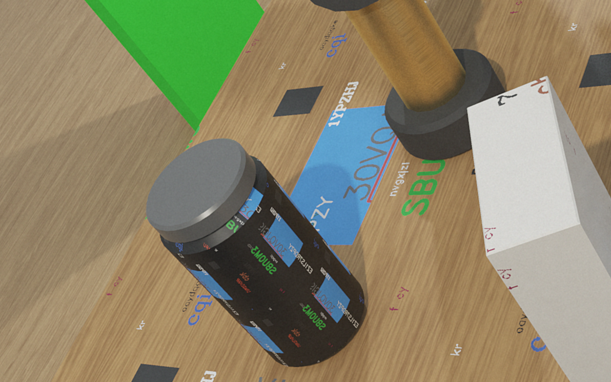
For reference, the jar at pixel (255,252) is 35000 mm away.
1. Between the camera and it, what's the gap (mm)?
35000 mm can't be right. It looks like about 598 mm.
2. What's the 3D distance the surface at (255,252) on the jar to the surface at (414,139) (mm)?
177 mm or so.
